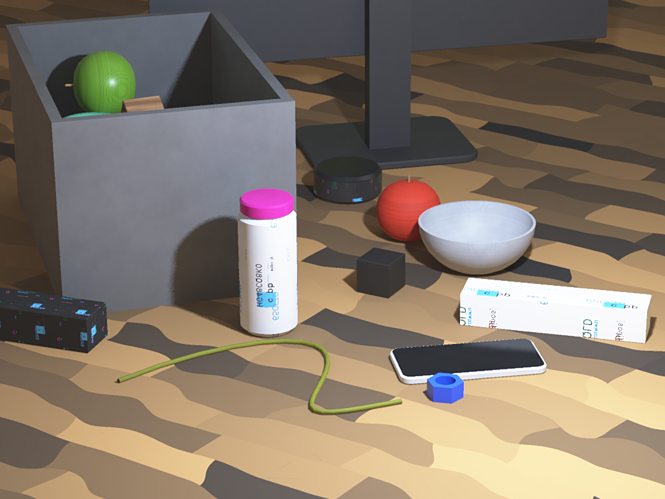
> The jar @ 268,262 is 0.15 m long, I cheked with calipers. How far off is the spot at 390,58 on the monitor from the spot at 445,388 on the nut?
approximately 0.71 m
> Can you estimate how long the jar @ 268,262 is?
0.15 m
